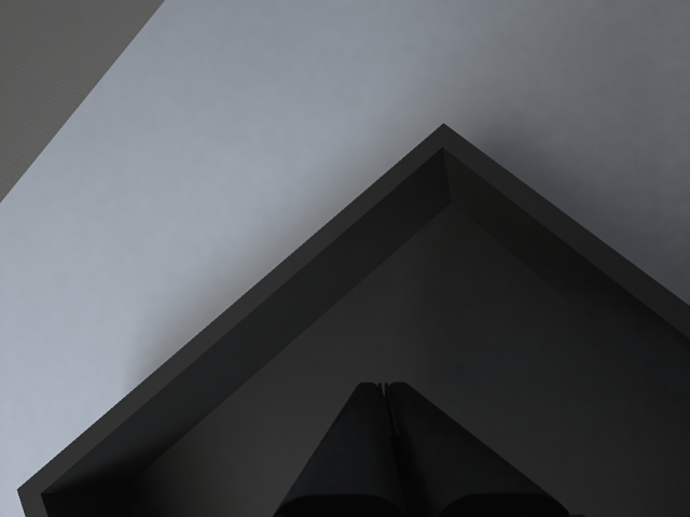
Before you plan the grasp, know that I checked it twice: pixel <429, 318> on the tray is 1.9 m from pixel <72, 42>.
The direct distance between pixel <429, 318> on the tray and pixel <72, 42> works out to 1.9 m.
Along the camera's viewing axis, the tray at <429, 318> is 0.161 m out.
